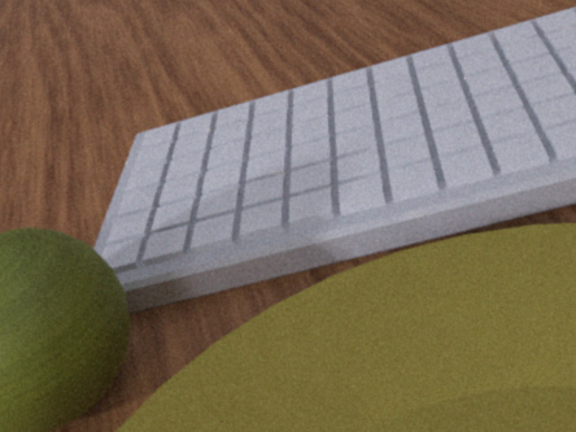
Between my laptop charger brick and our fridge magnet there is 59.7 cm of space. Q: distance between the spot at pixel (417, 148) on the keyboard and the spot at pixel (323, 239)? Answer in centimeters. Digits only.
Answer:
5.3
